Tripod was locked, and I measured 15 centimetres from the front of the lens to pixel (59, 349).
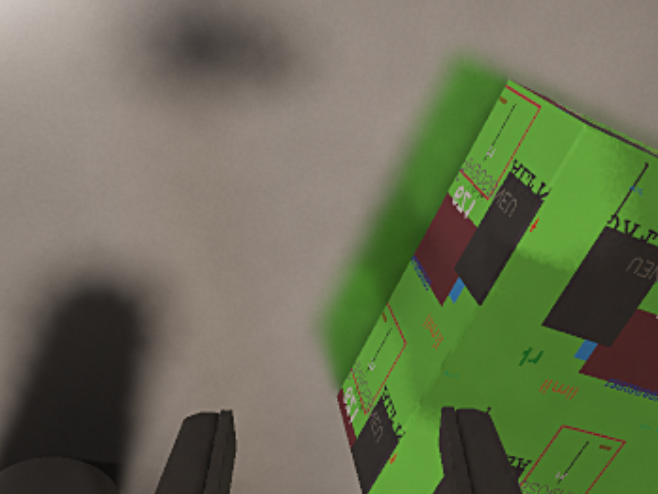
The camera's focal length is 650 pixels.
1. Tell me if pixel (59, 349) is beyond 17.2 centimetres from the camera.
No.
